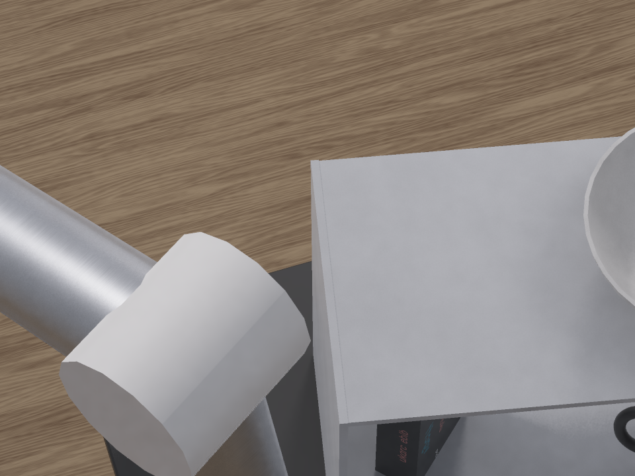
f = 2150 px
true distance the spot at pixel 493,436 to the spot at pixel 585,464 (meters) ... 0.08
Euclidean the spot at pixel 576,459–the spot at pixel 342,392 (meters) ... 0.36
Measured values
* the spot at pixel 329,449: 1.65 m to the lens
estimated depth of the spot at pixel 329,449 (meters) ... 1.65
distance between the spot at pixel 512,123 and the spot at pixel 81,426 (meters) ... 0.71
